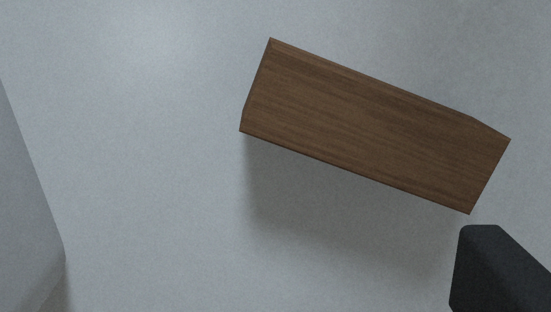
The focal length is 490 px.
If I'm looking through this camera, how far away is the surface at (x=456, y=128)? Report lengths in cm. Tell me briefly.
The surface at (x=456, y=128) sits about 21.1 cm away.
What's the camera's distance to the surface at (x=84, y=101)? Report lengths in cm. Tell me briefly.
24.7 cm.
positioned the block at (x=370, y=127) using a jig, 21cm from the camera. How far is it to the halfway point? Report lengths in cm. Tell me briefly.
It works out to 10.5 cm.
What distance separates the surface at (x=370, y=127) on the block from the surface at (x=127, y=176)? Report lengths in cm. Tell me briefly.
It comes to 13.3 cm.
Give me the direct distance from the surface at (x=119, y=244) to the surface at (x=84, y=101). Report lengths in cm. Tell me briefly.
8.2 cm
